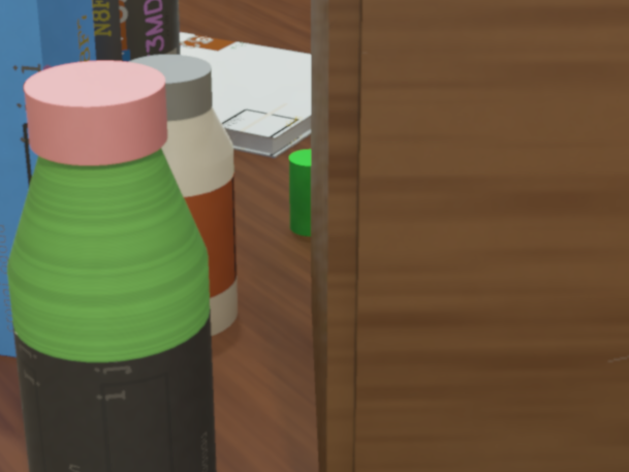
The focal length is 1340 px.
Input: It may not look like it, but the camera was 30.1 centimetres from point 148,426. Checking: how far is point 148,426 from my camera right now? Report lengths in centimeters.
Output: According to the information above, 30.1 cm.
